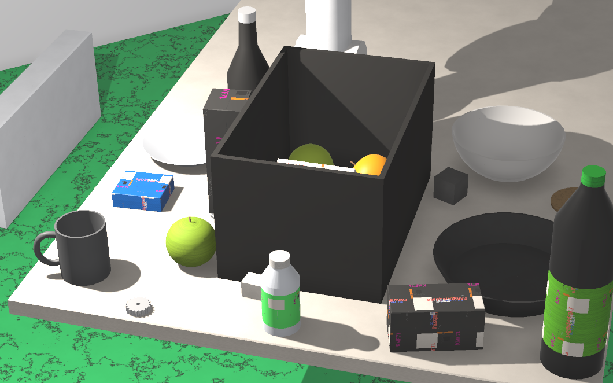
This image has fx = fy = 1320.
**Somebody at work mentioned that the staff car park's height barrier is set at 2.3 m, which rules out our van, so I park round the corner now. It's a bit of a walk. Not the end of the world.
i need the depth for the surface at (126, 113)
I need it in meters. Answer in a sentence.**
The camera is separated from the surface at (126, 113) by 4.11 m.

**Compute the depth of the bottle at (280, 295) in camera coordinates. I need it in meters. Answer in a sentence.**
The depth of the bottle at (280, 295) is 1.88 m.

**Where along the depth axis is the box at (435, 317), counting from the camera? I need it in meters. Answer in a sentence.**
The distance between the lens and the box at (435, 317) is 1.85 m.

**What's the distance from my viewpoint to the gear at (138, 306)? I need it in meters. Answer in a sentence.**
Relative to the camera, the gear at (138, 306) sits at a depth of 1.97 m.

